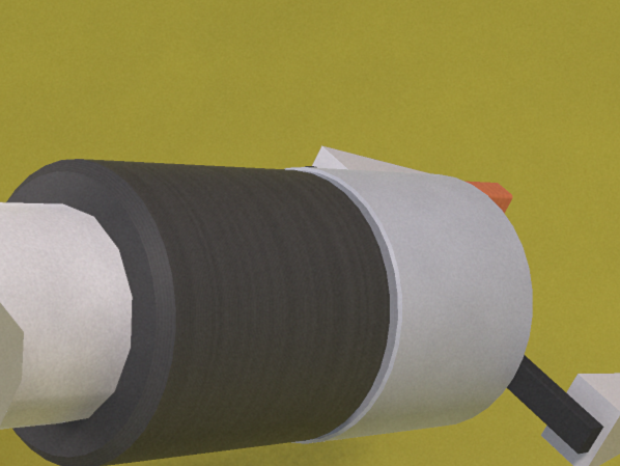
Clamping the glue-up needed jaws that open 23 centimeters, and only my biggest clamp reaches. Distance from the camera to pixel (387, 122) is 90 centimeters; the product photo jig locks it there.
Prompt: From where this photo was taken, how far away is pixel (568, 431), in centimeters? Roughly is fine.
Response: The camera is 45 centimeters from pixel (568, 431).

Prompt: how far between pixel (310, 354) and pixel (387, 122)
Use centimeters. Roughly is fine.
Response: 51 centimeters

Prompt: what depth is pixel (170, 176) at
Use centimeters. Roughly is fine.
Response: Depth: 39 centimeters.

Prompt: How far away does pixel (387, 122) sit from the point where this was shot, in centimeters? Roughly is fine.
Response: 90 centimeters, going by the figure you gave.

